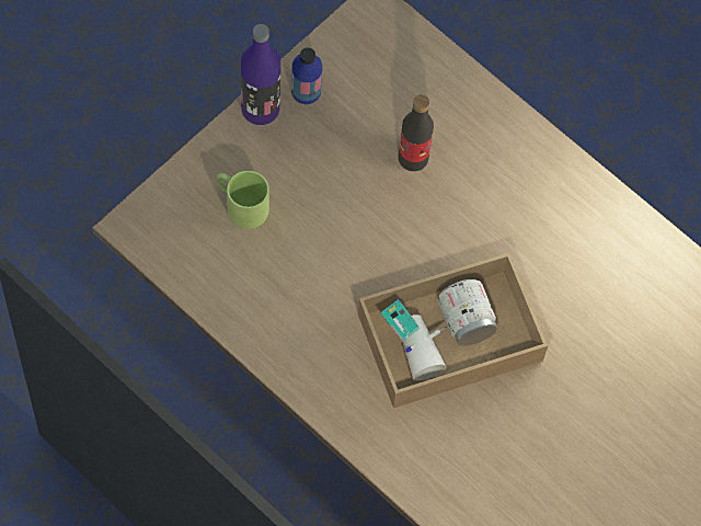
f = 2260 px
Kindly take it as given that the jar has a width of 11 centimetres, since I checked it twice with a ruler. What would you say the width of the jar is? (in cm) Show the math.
Actual size = 11.0 cm, as given
Answer: 11.0 cm
